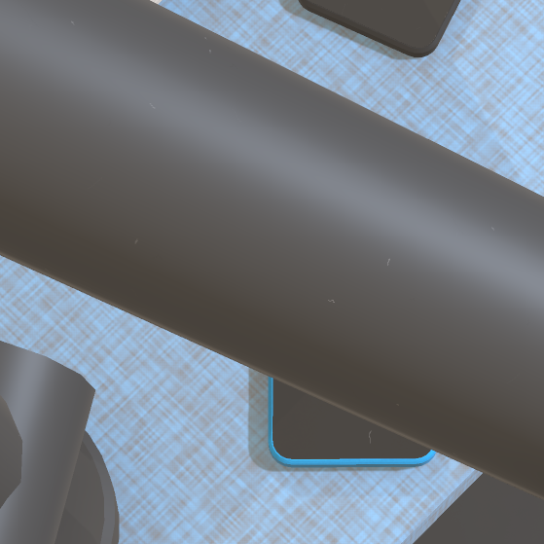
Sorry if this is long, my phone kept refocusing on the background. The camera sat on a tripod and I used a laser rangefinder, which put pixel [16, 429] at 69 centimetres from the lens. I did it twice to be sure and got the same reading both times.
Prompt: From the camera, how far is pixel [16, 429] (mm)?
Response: 690 mm from the camera.

